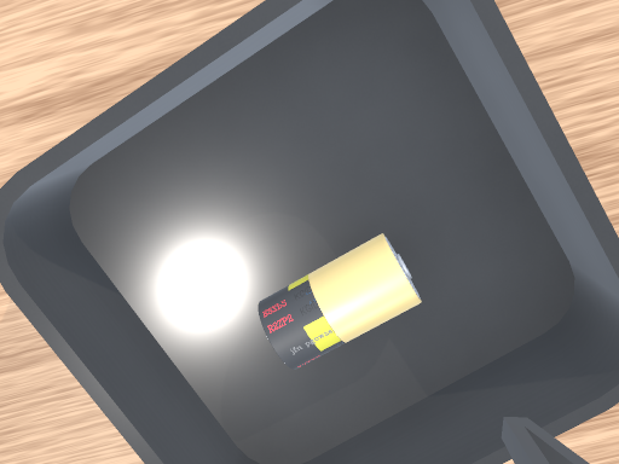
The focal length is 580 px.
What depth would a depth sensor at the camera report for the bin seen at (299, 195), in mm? Depth: 252 mm.
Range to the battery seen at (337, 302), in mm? That's 230 mm.
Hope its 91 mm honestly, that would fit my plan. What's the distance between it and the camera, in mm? Close to 230 mm.
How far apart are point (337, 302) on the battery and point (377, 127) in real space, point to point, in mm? I get 75 mm.
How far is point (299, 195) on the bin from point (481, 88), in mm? ~86 mm
